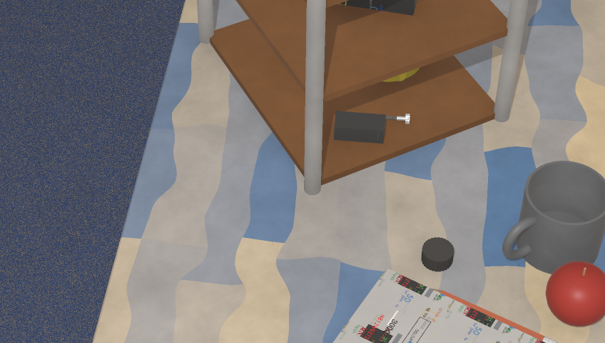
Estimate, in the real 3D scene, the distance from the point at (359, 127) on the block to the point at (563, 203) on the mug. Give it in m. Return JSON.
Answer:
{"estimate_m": 0.24}
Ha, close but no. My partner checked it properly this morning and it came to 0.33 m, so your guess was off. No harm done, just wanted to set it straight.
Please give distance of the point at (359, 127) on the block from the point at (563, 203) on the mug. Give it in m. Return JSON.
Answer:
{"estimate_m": 0.33}
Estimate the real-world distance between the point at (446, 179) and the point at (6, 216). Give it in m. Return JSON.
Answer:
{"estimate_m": 1.5}
